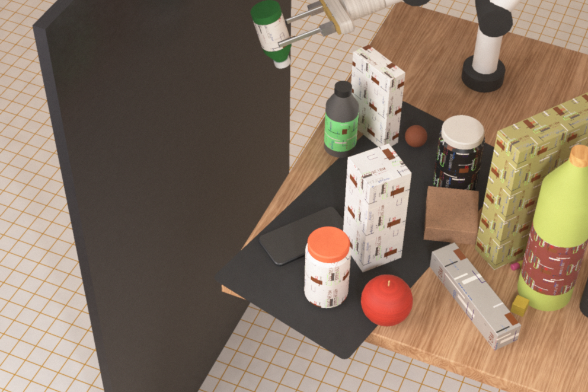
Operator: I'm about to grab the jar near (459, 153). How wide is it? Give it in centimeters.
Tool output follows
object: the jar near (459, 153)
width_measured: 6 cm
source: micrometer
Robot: 6 cm wide.
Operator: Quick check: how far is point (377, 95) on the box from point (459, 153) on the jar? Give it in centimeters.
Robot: 15 cm
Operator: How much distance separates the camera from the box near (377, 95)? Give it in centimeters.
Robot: It's 157 cm away.
